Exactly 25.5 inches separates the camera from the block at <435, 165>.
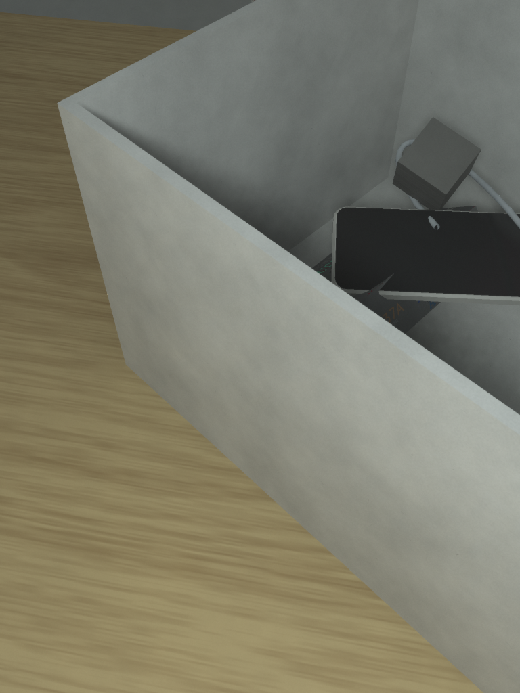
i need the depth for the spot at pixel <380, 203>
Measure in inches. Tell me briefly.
34.3 inches from the camera.

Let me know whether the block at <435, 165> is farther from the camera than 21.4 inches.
Yes

